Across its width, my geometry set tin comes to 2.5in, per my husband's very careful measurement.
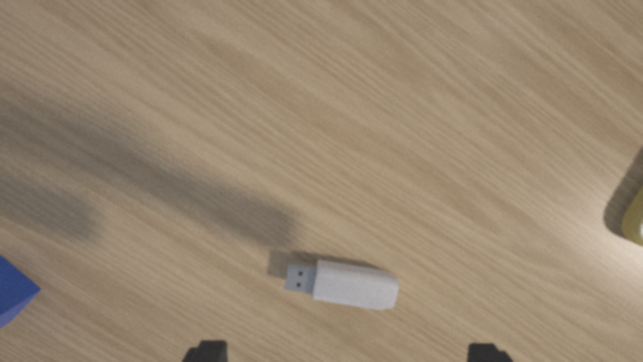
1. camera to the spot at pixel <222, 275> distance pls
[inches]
6
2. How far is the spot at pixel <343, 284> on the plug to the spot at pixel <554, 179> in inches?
3.8
